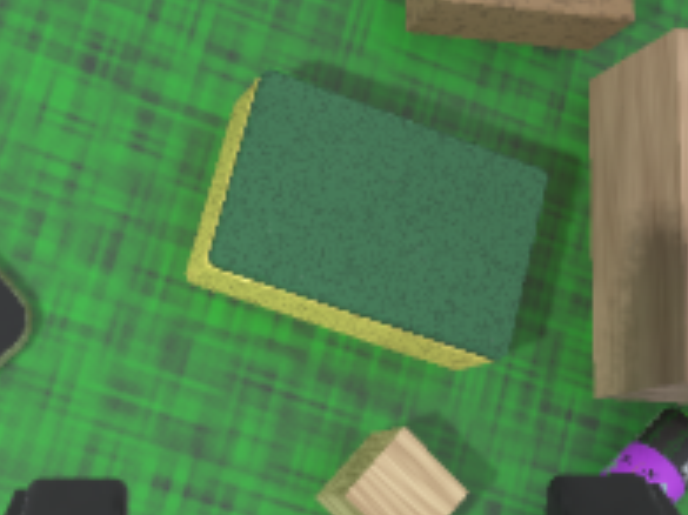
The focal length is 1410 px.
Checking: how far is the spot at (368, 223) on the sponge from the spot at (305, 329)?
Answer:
about 4.2 centimetres
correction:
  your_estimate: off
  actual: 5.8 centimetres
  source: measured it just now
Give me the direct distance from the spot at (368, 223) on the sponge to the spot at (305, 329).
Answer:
5.8 centimetres
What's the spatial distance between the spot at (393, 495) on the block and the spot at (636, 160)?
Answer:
about 17.3 centimetres
